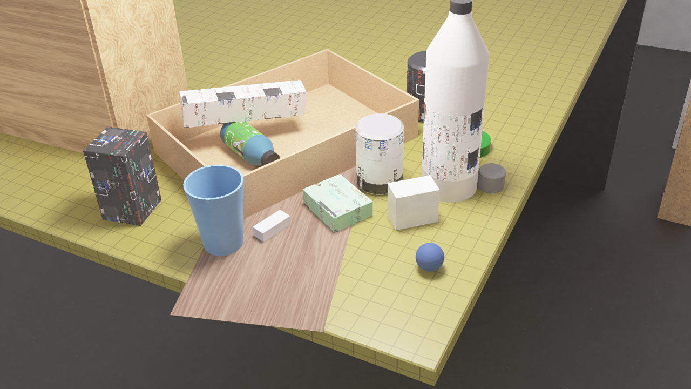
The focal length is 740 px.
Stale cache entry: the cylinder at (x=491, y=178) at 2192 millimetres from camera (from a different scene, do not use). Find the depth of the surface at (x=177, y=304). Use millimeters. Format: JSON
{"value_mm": 992}
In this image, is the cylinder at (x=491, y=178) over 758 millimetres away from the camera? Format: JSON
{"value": true}
